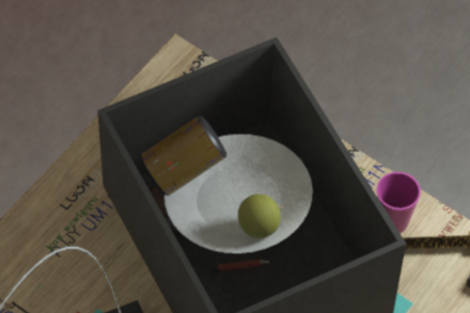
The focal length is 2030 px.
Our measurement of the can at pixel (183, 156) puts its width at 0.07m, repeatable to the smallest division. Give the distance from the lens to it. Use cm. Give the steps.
Actual size = 7.0 cm, as given
Edges: (169, 136), (197, 177)
Size in the image = sqrt((197 - 169)^2 + (177 - 136)^2) = 50 px
Depth = focal length * actual size / size in the image = 2030 * 7.0 / 50 = 284.2 cm
